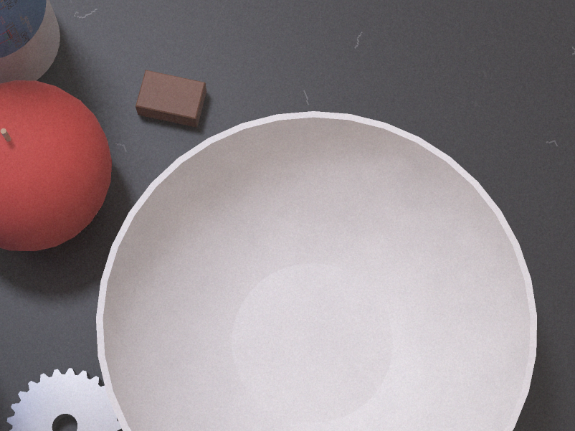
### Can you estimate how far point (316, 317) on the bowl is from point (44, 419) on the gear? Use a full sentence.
Point (44, 419) on the gear and point (316, 317) on the bowl are 13.9 cm apart.

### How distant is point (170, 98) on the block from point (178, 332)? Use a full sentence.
Measured in 3D, the distance from point (170, 98) on the block to point (178, 332) is 12.1 cm.

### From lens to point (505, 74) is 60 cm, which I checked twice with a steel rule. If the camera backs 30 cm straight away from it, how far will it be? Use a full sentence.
It works out to 90 cm.

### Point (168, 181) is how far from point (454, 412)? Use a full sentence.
In the real scene, point (454, 412) and point (168, 181) are separated by 16.6 cm, point to point.

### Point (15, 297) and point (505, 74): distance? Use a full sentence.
The segment joining point (15, 297) and point (505, 74) has a length of 27.1 cm.

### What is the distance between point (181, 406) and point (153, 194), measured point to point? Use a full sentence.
A string stretched from point (181, 406) to point (153, 194) would measure 9.8 cm.

